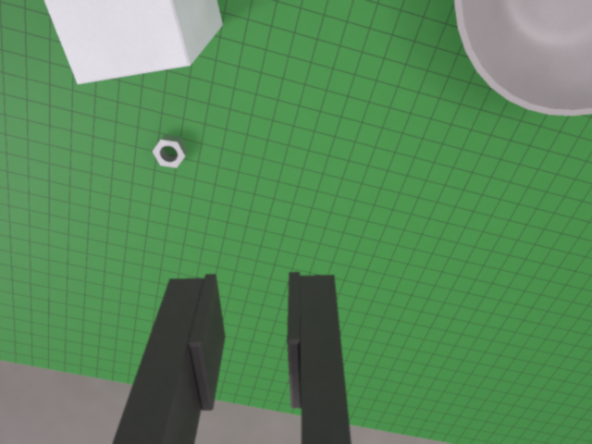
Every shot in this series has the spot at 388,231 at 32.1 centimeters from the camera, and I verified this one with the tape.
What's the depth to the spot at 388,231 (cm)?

32.1

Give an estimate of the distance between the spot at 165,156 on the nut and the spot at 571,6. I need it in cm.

22.8

